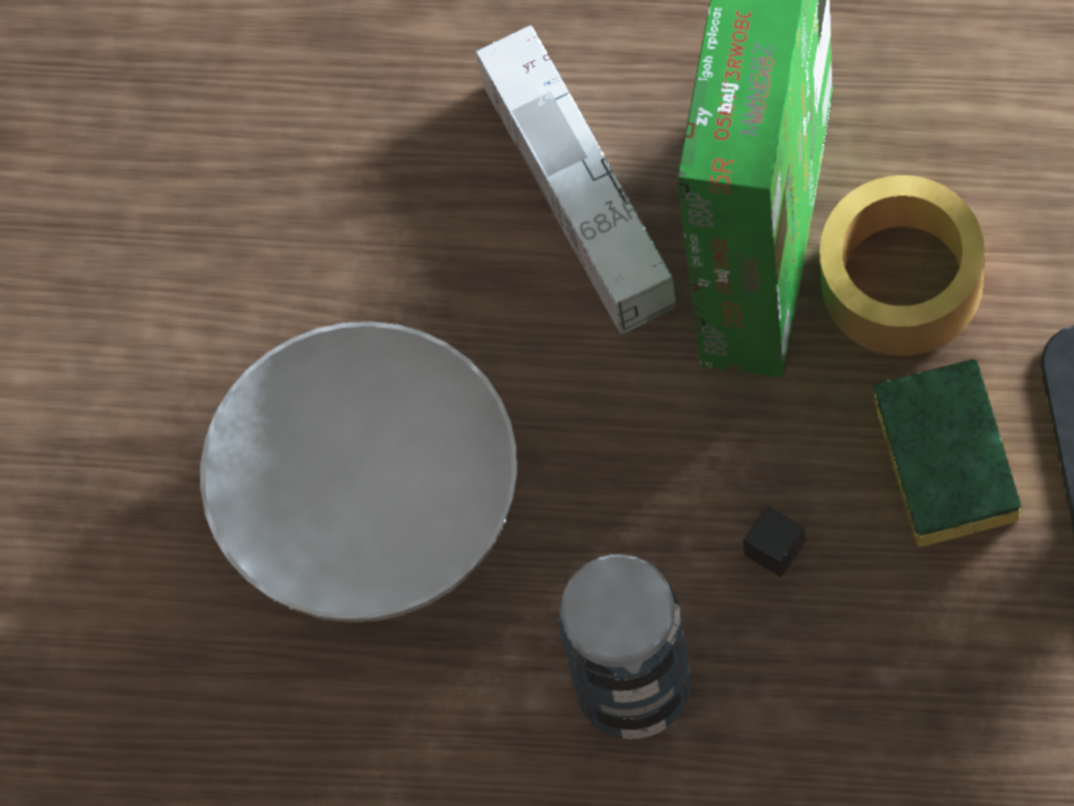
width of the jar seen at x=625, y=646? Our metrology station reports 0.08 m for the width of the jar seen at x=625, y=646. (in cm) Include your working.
Real span ≈ 8.0 cm (from the question)
Answer: 8.0 cm
